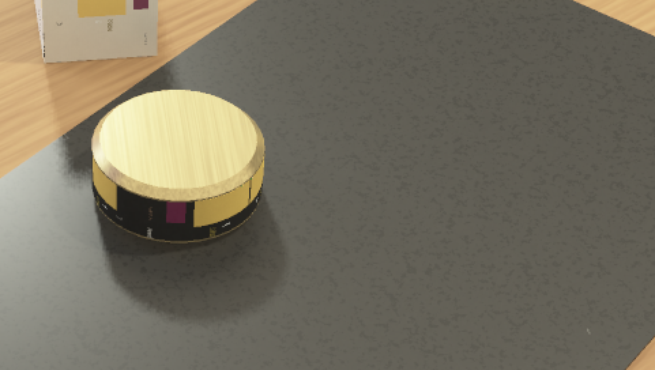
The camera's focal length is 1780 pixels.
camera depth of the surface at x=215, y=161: 34 inches
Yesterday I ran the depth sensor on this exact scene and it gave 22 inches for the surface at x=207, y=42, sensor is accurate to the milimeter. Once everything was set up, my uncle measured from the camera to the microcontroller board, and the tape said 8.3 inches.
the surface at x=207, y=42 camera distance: 22 inches
